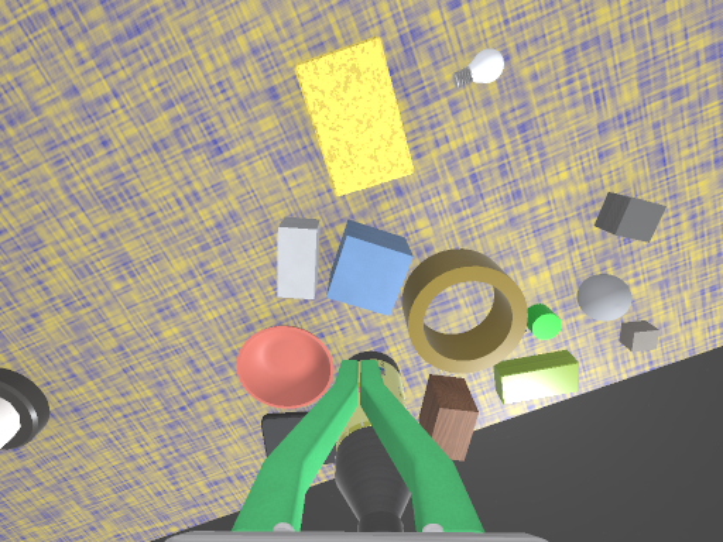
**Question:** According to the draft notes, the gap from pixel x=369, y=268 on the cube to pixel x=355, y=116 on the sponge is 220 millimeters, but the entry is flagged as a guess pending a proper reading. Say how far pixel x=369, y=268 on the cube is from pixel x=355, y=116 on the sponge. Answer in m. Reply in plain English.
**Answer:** ~0.114 m

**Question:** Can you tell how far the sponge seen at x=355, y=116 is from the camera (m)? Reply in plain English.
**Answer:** It's about 0.295 m away.

